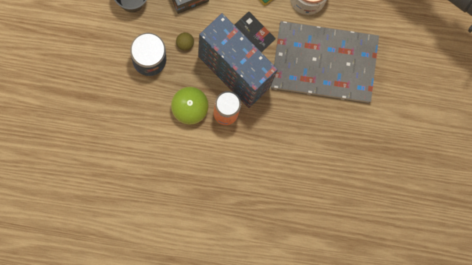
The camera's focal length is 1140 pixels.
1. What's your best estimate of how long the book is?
0.22 m.
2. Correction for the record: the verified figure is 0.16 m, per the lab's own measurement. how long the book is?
0.16 m.
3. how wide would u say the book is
0.11 m
